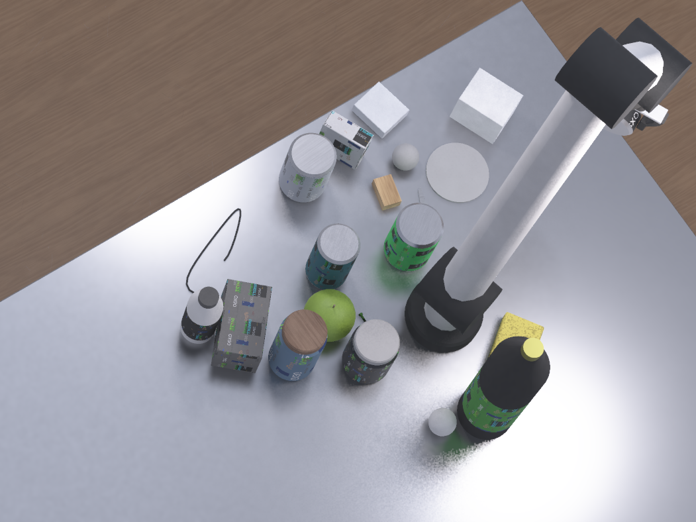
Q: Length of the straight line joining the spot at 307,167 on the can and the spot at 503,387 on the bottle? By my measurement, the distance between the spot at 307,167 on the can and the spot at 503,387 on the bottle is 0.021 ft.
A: It looks closer to 1.6 ft, so I'd double-check that 0.021 ft.
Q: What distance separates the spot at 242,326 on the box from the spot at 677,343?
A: 2.3 ft
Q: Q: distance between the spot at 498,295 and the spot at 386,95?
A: 1.2 ft
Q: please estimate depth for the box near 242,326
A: 12.8 ft
